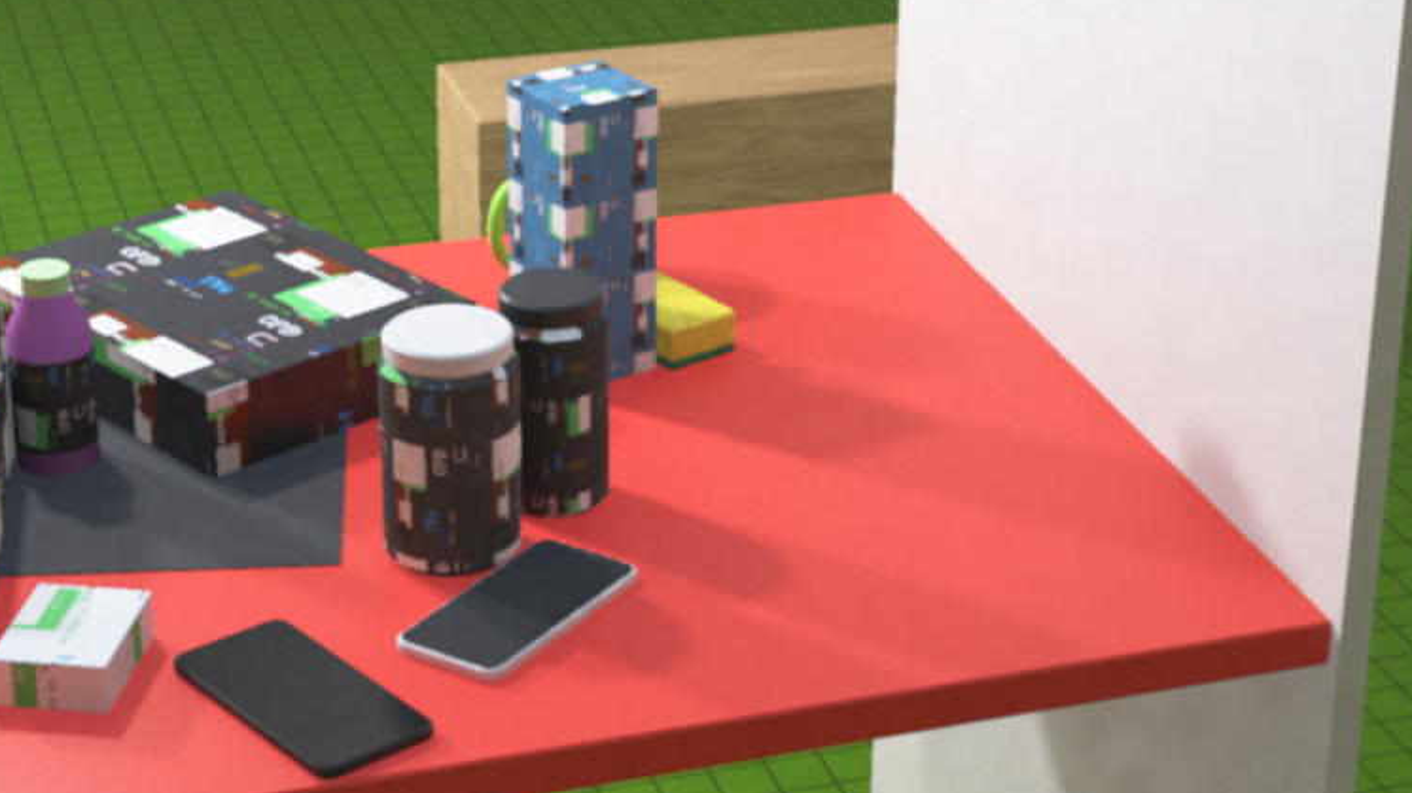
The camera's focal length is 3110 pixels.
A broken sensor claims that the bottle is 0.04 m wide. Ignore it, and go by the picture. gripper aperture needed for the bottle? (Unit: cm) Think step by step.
Depth: about 190.3 cm
Edges: (8, 371), (93, 365)
Apparent size = sqrt((93 - 8)^2 + (371 - 365)^2) = 85 px
Real size = depth * apparent size / focal length = 190.3 * 85 / 3110 = 5.2 cm
